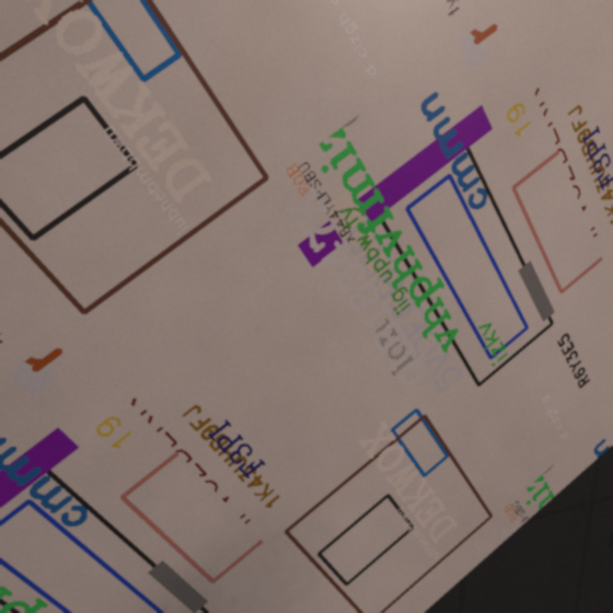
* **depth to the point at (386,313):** 5.8 inches
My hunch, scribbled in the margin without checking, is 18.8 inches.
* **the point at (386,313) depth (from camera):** 5.8 inches
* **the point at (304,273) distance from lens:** 5.4 inches
